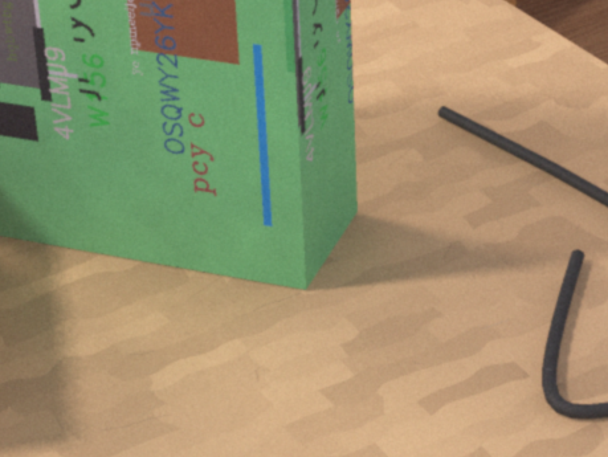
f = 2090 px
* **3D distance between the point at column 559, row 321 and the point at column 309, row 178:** 4.3 inches.
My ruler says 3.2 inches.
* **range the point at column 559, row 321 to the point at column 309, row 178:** 3.2 inches.
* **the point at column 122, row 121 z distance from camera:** 23.6 inches.
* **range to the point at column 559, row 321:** 22.9 inches.
